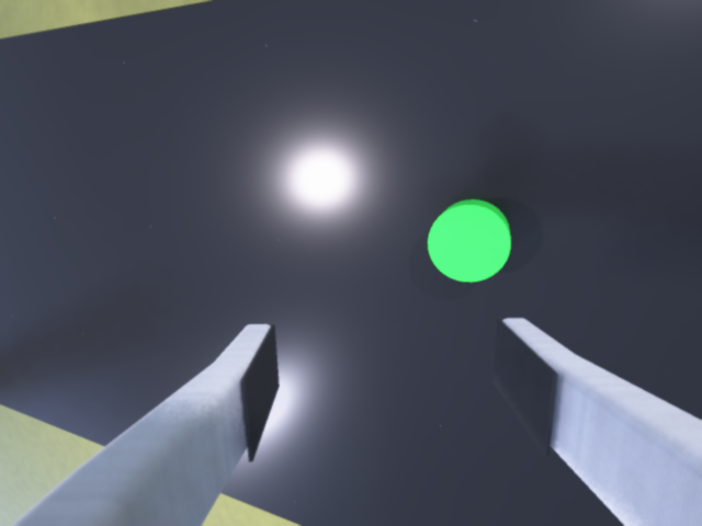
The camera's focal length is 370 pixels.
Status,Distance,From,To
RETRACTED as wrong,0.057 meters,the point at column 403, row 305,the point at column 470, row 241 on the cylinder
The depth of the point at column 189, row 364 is 0.438 meters.
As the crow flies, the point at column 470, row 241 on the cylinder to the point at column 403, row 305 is 0.09 meters.
